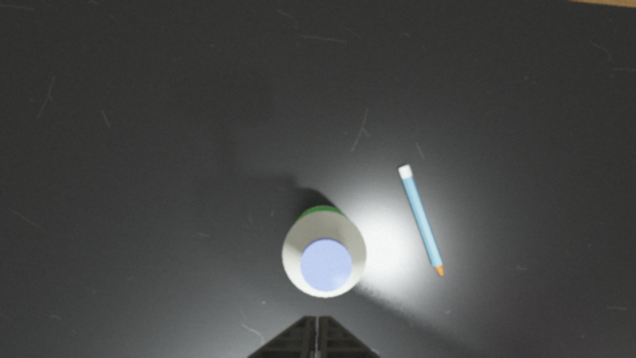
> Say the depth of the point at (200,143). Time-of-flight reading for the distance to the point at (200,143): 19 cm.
19 cm
